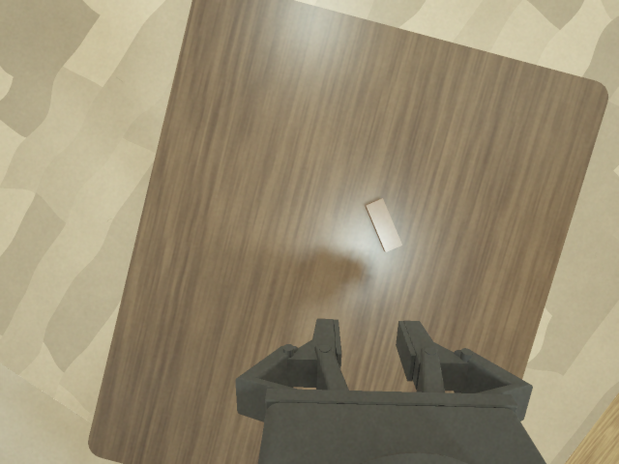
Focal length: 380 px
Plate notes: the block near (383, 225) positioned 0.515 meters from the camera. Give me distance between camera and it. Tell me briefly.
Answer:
0.515 meters, as you mentioned.
